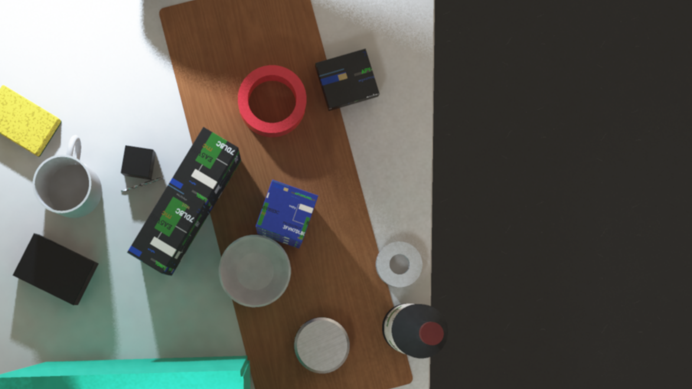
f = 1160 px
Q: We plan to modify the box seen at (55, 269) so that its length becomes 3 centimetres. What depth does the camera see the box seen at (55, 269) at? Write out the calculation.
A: Actual size ≈ 11.0 cm
Edges: (23, 253), (87, 285)
Size in the image = √((87 − 23)² + (285 − 253)²) = 72 px
Distance = focal length × actual size ÷ size in the image = 1160 × 11.0 ÷ 72 = 177.2 cm
